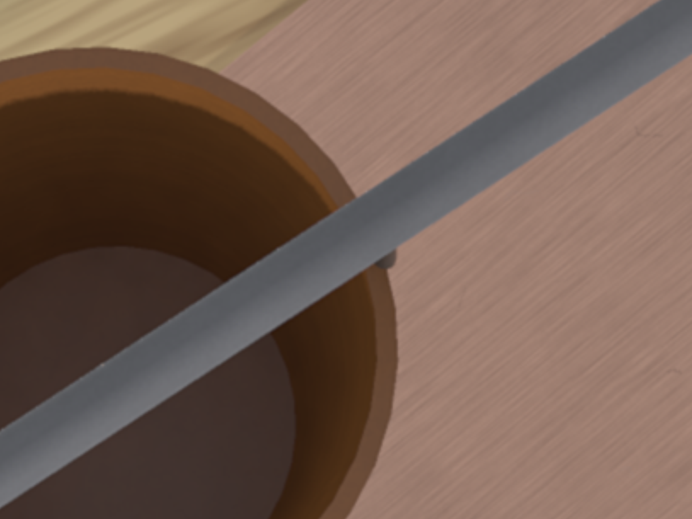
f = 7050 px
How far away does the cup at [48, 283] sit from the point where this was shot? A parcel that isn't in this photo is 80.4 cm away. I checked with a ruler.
108.1 cm
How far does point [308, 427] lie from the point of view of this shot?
106.2 cm
